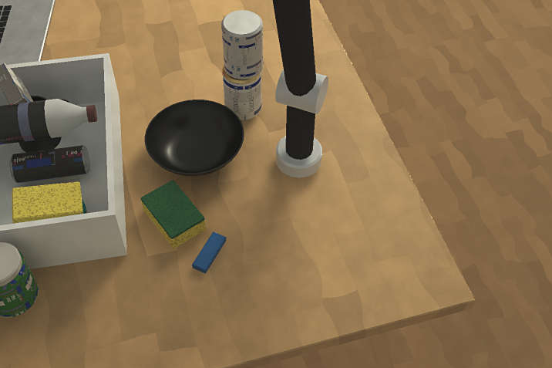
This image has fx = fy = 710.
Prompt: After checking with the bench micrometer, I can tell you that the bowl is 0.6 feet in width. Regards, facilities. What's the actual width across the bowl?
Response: 0.6 feet wide.

